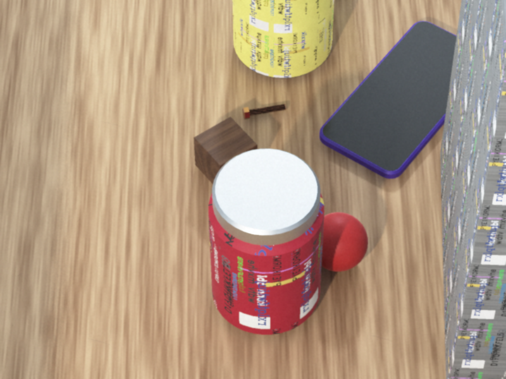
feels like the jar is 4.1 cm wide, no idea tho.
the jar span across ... 7 cm
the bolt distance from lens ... 117.7 cm
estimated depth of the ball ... 106.8 cm
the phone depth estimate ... 117.6 cm
